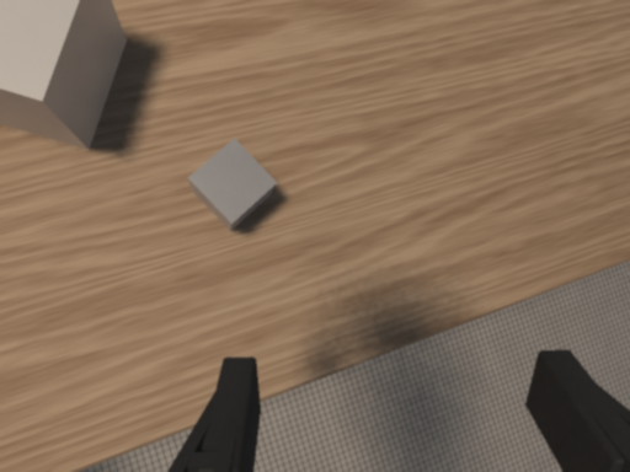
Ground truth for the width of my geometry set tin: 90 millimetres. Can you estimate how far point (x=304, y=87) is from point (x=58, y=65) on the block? About 124 millimetres apart.
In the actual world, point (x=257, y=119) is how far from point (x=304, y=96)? roughly 30 millimetres
